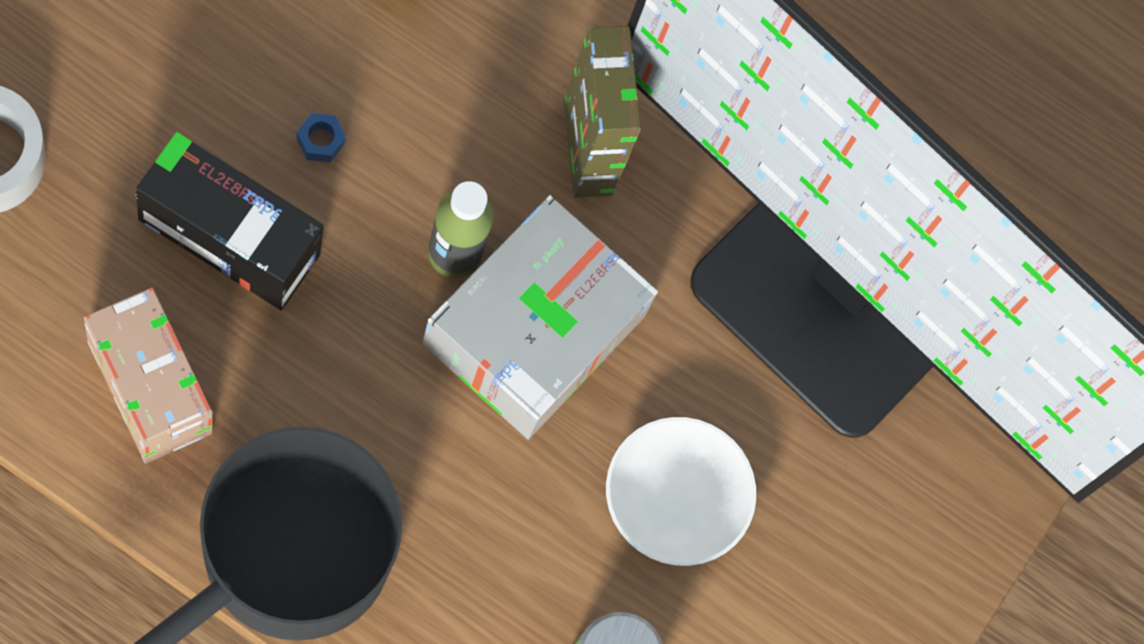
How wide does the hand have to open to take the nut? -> 0.04 metres
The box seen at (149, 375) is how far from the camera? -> 2.39 metres
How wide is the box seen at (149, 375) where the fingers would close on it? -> 0.07 metres
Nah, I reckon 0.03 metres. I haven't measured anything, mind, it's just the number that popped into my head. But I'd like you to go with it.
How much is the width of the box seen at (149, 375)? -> 0.07 metres
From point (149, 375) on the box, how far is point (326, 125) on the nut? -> 0.31 metres
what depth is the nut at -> 2.55 metres
